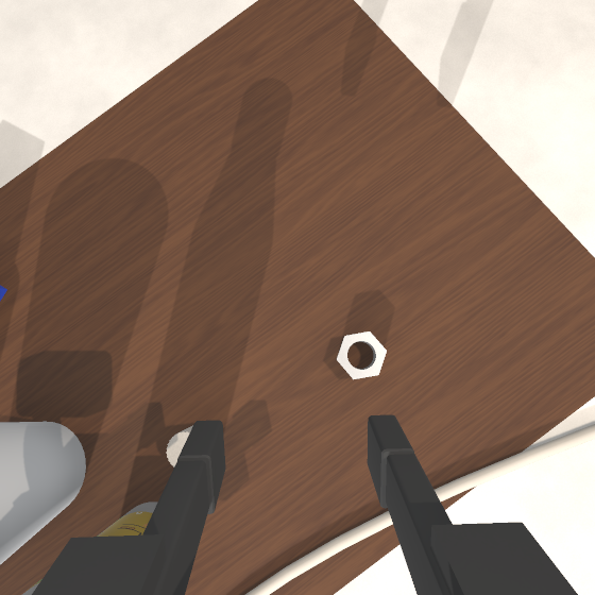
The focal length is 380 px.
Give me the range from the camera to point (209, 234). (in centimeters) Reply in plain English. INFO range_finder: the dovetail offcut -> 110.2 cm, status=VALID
The distance from the camera to point (209, 234) is 25.6 cm.

